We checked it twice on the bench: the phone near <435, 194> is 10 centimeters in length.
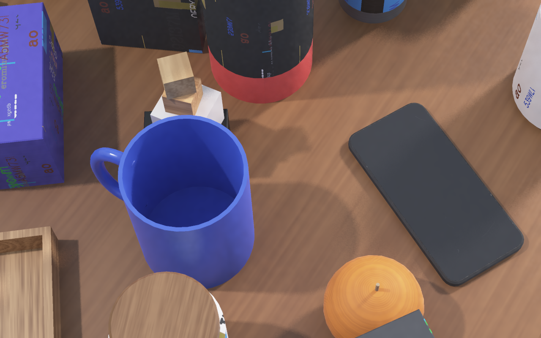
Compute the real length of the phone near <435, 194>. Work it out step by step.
Physical size = 10.0 cm (given)
Answer: 10.0 cm
